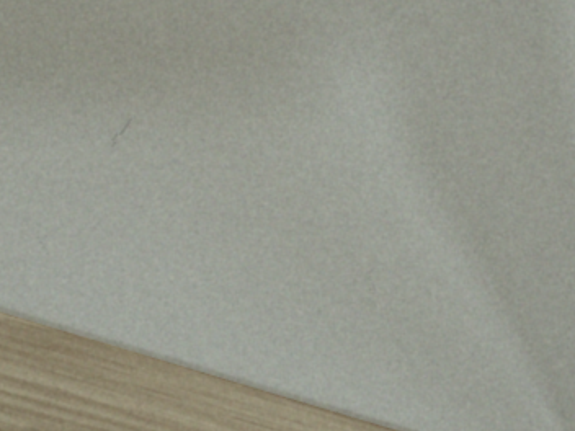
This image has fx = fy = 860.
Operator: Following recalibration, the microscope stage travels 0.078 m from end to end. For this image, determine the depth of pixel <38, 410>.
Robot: approx. 0.122 m
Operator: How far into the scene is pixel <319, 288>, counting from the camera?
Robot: approx. 0.121 m
